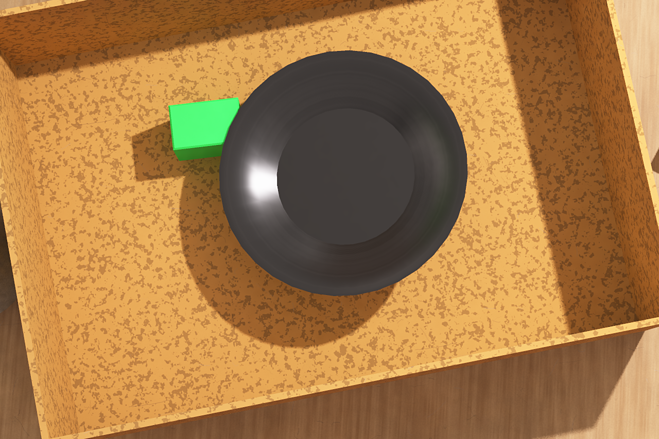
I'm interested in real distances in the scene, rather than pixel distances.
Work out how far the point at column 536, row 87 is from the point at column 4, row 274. About 370mm.
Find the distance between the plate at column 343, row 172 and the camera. About 998mm.
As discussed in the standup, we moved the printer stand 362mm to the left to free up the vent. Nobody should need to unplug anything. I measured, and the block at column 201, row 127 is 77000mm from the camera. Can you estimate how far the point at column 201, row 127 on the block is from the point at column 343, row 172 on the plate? About 96mm.
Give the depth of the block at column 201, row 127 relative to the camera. I think there's been a mix-up: it looks like 1002mm, not 77000mm.
